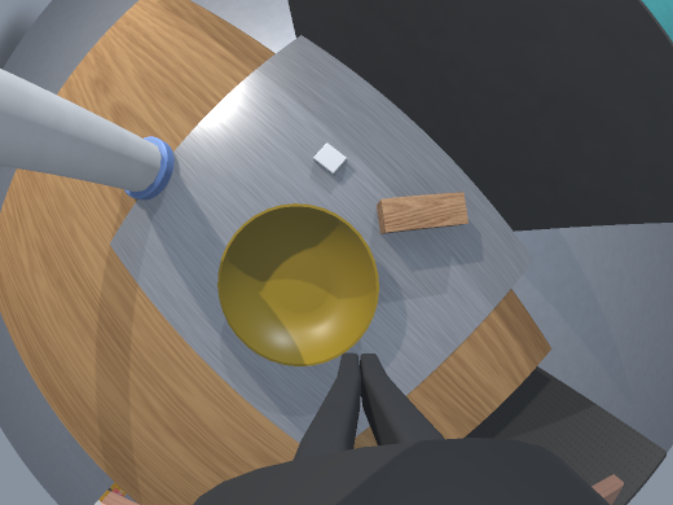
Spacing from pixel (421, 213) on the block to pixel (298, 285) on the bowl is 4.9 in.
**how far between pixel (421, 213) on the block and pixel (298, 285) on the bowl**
4.9 in

